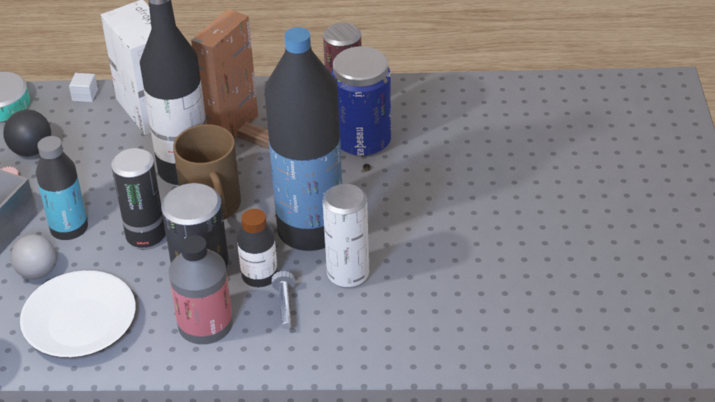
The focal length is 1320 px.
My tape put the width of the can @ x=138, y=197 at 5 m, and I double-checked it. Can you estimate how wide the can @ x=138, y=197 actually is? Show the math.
5 m can't be right, so I'll go by the picture.
Depth ≈ 167.1 cm
Endpoints: (119, 202), (159, 194)
Size in the image = sqrt((159 - 119)^2 + (202 - 194)^2) = 41 px
Real size = depth * size in the image / focal length = 167.1 * 41 / 1320 = 5.2 cm
